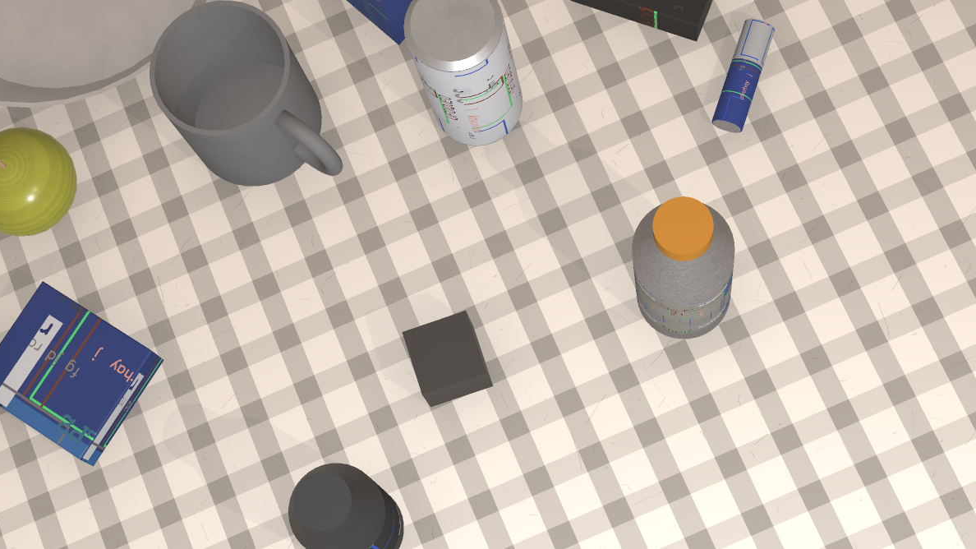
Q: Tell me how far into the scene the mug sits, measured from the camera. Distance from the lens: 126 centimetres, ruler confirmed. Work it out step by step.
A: Depth ≈ 126.0 cm (your figure)
No estimate is needed, so the answer is 126.0 cm.
